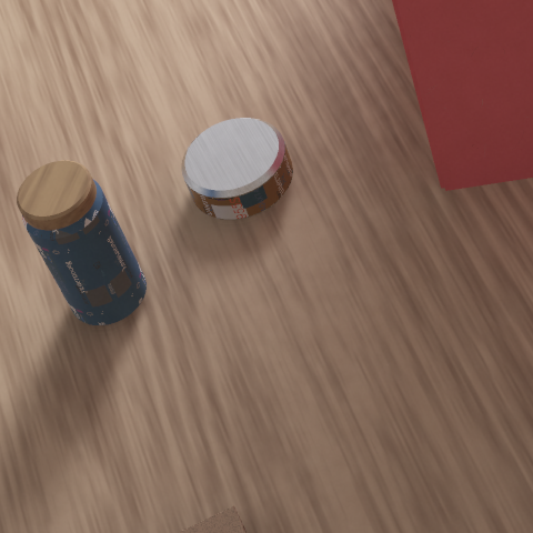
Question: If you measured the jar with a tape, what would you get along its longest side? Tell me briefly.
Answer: Along its longest axis, the jar measures 0.14 metres.

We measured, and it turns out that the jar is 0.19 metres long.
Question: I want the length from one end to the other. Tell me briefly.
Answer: The span of the jar along its longest direction is 0.19 metres.

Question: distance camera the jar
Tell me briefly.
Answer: The depth of the jar is 1.69 metres.

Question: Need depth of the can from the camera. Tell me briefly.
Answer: The range from the camera to the can is 1.83 metres.

